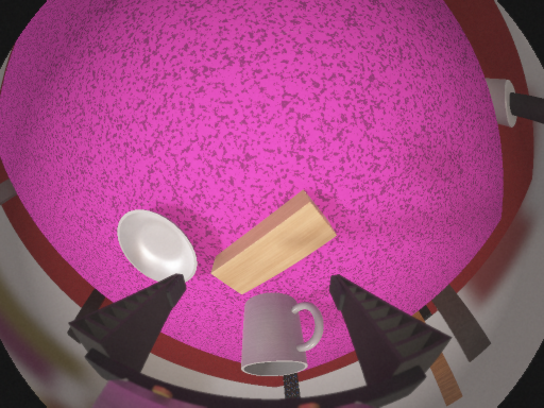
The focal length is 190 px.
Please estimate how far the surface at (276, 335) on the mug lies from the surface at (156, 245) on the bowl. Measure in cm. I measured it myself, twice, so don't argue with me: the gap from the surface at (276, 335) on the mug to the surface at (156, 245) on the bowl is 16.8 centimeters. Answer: The segment joining the surface at (276, 335) on the mug and the surface at (156, 245) on the bowl has a length of 16.8 centimeters.
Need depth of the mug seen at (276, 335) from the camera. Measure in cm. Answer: The camera is separated from the mug seen at (276, 335) by 17.1 centimeters.
